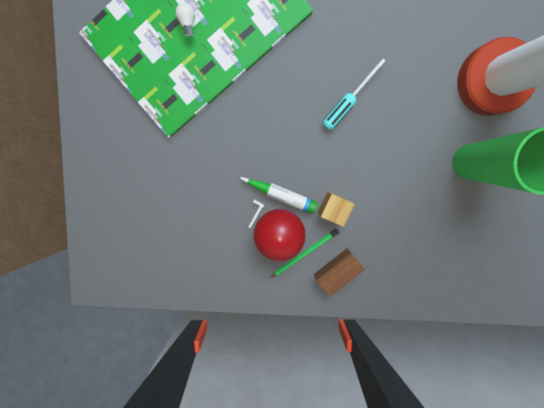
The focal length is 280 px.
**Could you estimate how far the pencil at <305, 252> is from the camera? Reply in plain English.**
The camera depth at the pencil at <305, 252> is 39 cm.

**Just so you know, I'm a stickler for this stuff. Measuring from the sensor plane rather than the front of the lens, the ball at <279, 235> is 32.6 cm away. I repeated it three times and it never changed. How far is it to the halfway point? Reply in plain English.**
It works out to 16.3 cm.

